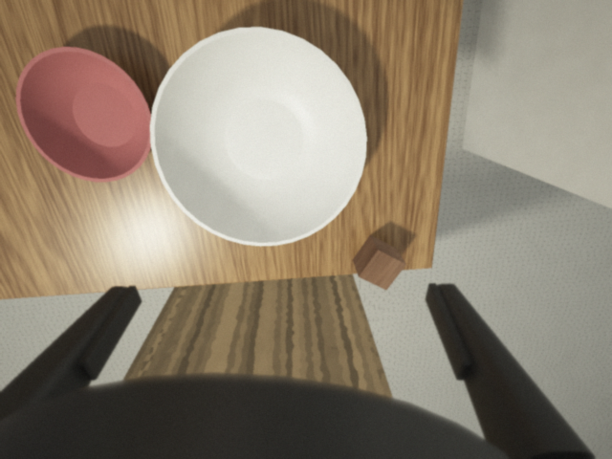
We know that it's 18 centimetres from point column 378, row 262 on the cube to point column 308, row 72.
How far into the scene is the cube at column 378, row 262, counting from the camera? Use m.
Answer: 0.321 meters
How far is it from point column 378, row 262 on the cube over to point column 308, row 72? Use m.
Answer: 0.18 meters
